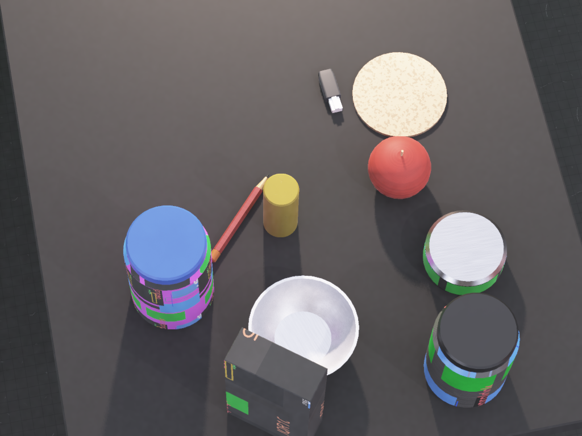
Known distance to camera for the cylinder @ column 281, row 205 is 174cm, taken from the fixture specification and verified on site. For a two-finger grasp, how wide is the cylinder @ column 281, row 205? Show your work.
Distance from the camera = 174.0 cm (as stated)
Opposite edges: (263, 205), (298, 205)
Size in the image = 298 - 263 = 35 px
Focal length: about 1710 px
Actual size = distance from the camera * size in the image / focal length = 174.0 * 35 / 1710 = 3.6 cm
